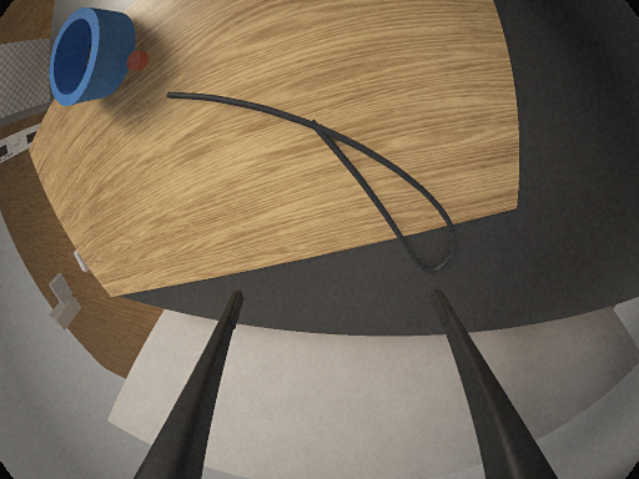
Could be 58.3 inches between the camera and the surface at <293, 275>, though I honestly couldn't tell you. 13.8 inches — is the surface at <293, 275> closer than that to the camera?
yes
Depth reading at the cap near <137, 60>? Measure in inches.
~5 inches
